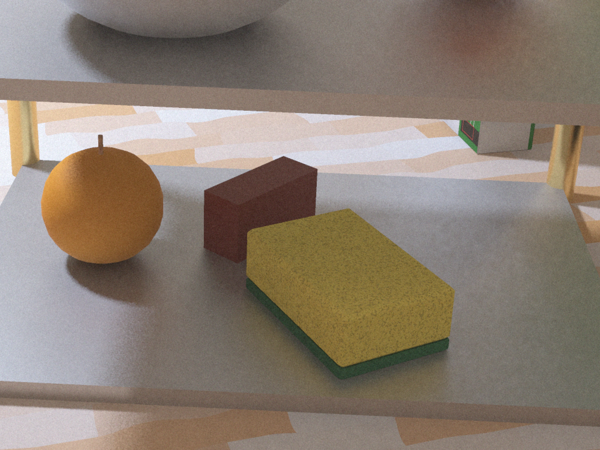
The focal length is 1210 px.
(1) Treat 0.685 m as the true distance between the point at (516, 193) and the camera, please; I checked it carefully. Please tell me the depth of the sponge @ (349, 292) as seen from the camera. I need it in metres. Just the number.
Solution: 0.515
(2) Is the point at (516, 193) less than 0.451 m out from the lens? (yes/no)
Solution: No
